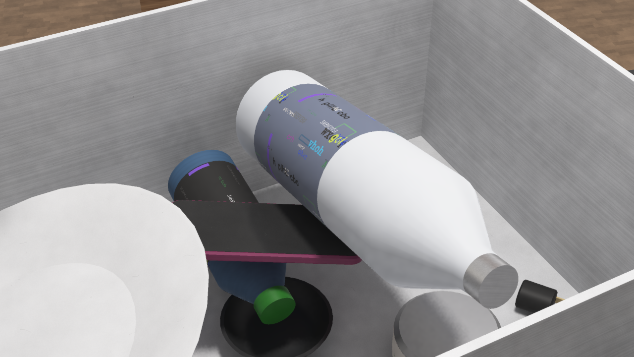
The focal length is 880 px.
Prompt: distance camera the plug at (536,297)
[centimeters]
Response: 73

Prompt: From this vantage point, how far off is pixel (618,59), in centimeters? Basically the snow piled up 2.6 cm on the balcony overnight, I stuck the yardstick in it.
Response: 260

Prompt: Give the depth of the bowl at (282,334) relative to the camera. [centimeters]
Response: 72

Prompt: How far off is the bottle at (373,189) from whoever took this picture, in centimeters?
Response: 59

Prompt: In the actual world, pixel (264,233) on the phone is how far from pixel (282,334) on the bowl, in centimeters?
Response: 10

